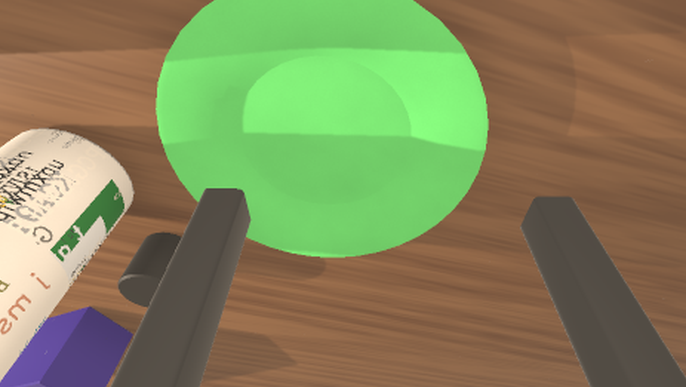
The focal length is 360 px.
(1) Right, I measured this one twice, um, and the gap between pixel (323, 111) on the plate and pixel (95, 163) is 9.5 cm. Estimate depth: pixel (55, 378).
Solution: 21.2 cm
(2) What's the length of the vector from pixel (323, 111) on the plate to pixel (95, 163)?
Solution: 9.5 cm
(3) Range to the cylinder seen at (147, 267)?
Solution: 17.4 cm
